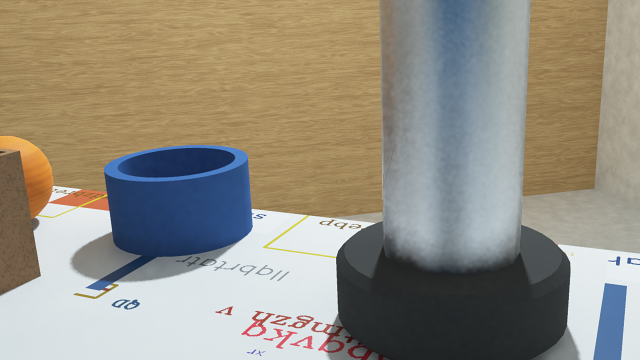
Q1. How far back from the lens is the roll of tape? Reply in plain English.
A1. It's roughly 40.9 centimetres from the lens.

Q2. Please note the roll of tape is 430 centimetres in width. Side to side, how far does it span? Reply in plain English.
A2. That 430 centimetres doesn't fit this picture. I'd estimate 8.9 centimetres.

